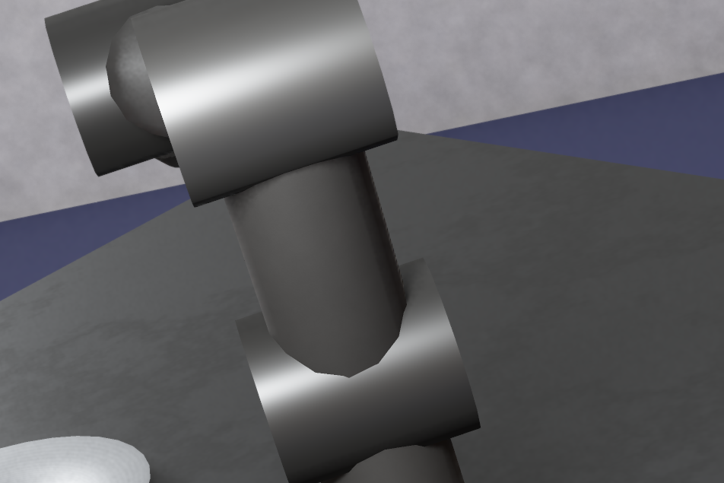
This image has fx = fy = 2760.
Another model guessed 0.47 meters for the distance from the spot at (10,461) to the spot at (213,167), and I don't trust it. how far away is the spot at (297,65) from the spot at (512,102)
3.26 meters
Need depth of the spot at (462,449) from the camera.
1.72 meters
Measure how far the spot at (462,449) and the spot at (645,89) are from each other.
2.81 meters
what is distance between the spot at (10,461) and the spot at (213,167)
0.63 meters
